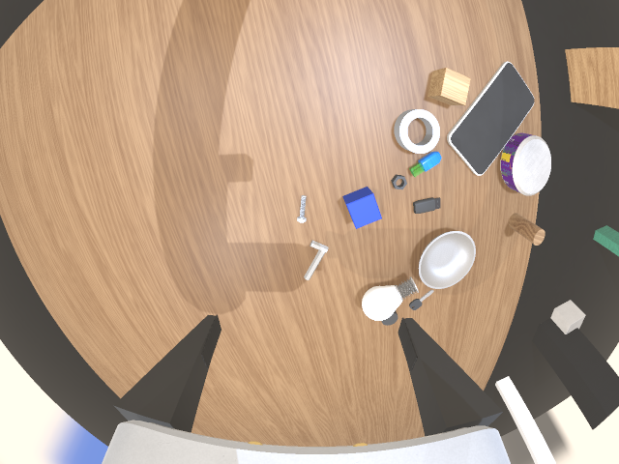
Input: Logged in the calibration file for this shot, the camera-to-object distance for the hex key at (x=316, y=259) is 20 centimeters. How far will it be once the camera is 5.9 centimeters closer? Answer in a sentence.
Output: It works out to 14.1 centimeters.
